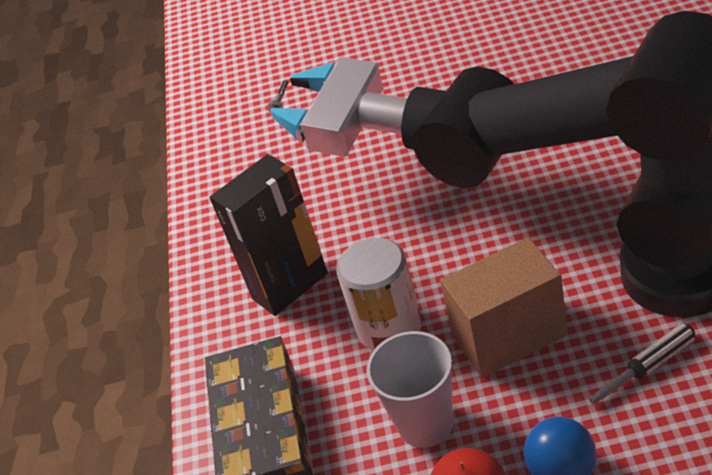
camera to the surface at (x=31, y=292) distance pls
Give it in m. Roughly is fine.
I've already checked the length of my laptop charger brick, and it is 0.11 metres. 2.69
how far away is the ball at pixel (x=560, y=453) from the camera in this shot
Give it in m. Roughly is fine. 0.94
